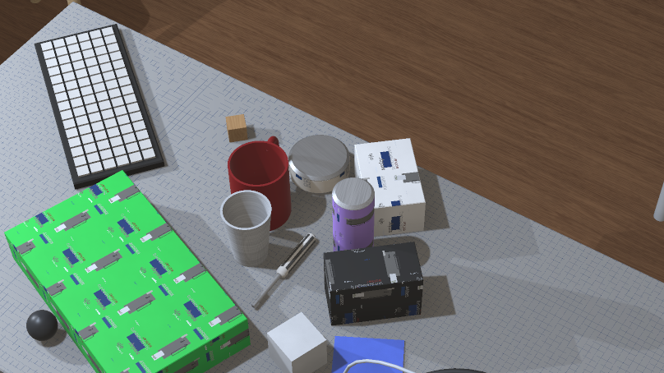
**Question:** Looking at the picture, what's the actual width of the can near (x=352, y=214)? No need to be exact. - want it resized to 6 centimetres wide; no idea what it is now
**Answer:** 5 centimetres

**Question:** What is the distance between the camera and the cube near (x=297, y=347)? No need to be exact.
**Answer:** 152 centimetres

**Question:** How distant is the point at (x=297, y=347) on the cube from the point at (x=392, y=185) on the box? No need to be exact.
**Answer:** 28 centimetres

